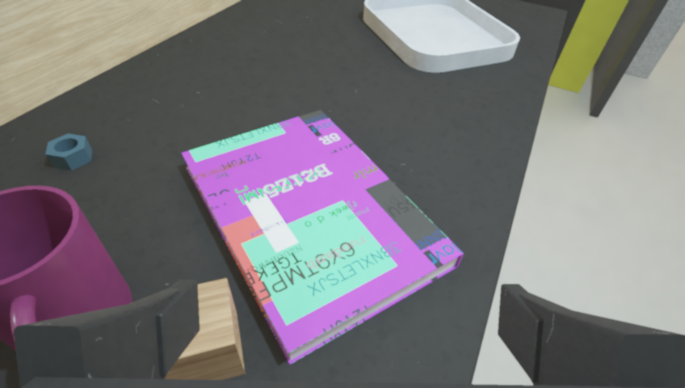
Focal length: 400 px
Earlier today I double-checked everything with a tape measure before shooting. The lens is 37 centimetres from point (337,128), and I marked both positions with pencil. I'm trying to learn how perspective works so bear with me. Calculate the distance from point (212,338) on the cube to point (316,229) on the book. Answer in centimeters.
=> It comes to 10.6 cm.
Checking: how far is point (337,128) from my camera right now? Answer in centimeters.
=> That's given as 37 cm.
